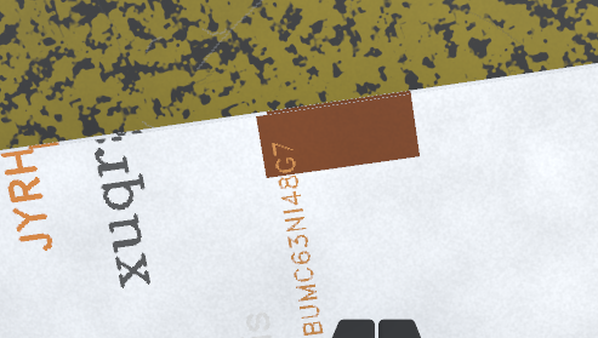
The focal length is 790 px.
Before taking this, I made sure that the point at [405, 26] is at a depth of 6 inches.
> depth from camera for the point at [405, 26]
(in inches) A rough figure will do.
6 inches
